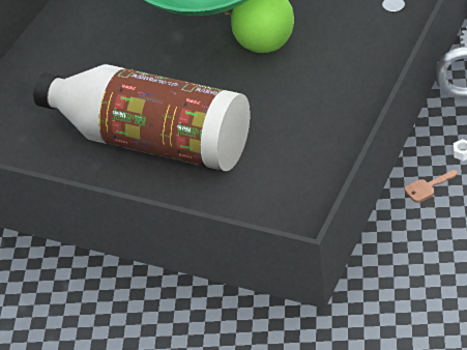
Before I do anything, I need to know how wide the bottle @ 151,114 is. 0.07 metres
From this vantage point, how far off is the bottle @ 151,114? 1.2 metres
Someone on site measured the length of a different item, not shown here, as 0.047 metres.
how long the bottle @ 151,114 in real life 0.19 metres
